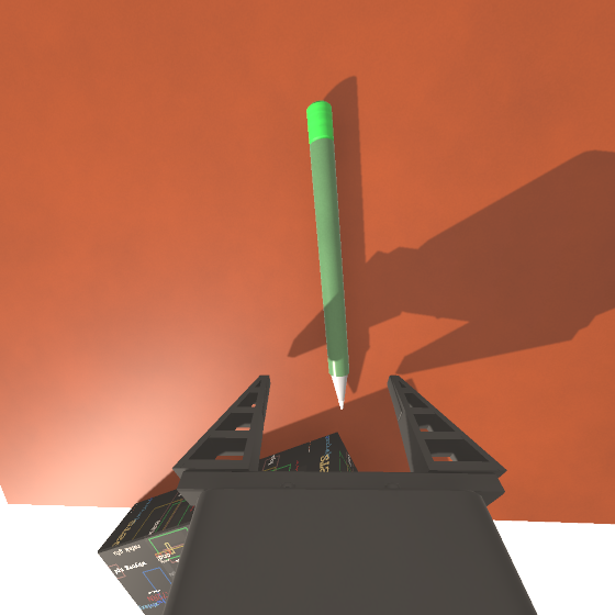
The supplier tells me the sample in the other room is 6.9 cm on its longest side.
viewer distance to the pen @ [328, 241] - 10.7 cm.
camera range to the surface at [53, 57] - 11.2 cm.
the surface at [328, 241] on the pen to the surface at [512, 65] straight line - 10 cm.
